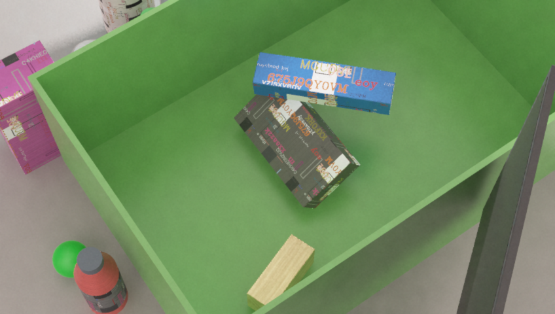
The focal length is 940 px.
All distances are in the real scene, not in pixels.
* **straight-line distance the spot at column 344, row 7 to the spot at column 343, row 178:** 0.311 metres
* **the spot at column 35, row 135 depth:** 1.239 metres
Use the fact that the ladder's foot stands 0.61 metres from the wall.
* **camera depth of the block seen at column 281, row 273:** 1.181 metres
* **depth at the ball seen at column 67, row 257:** 1.194 metres
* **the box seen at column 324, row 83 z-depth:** 1.232 metres
